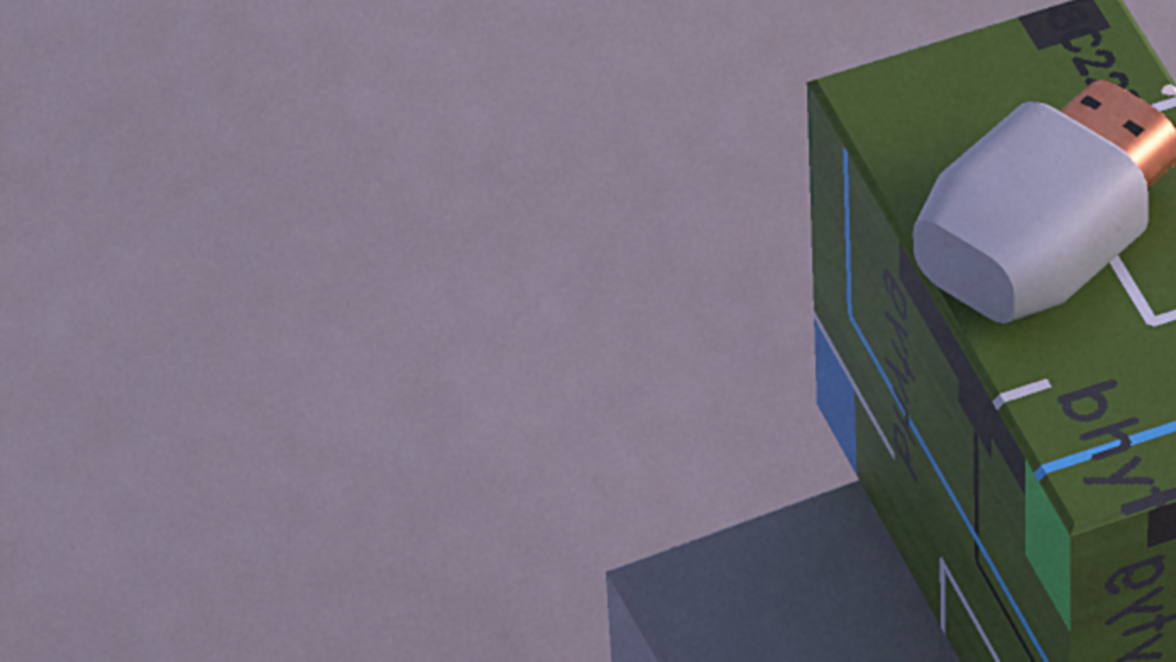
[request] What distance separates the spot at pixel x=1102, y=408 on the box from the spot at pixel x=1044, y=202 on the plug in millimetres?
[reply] 21mm.
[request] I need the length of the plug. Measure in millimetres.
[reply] 28mm.
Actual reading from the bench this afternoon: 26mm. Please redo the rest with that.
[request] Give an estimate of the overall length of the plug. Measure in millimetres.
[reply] 26mm.
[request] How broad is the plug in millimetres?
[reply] 16mm.
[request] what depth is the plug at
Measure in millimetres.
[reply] 635mm.
